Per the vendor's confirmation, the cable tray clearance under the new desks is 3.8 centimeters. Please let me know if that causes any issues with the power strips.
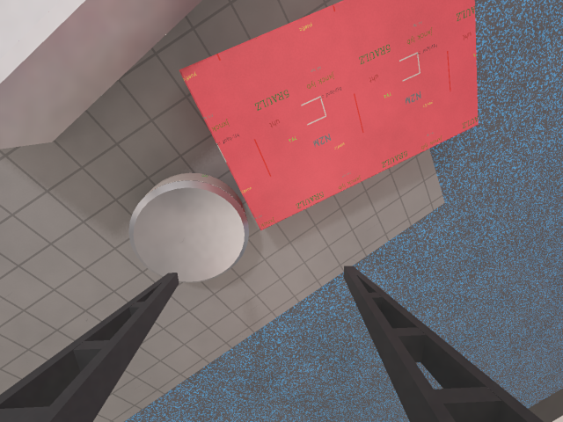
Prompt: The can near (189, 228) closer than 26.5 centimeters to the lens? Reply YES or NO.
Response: YES

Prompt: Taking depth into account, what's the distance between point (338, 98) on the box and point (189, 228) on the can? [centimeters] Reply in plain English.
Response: Roughly 13.7 centimeters.

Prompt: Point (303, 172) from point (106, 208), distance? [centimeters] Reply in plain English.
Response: Estimated: 15.7 centimeters.

